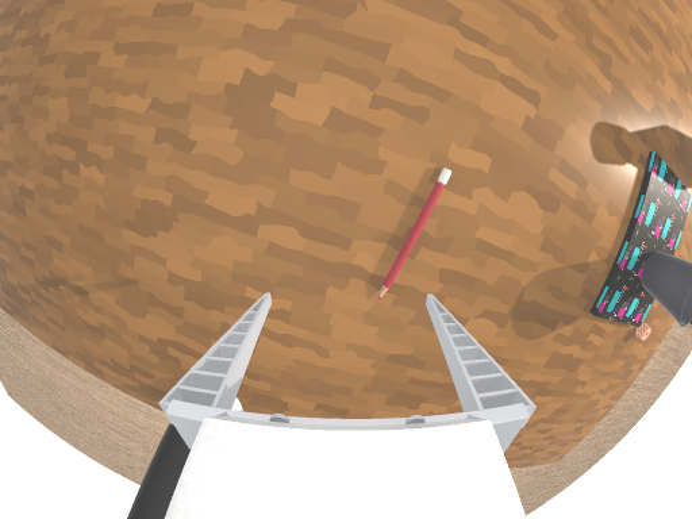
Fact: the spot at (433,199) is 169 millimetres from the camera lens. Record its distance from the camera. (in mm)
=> 169 millimetres.
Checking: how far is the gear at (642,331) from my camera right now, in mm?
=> 217 millimetres from the camera.
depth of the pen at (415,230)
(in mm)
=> 177 millimetres.
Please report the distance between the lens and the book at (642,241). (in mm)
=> 177 millimetres.
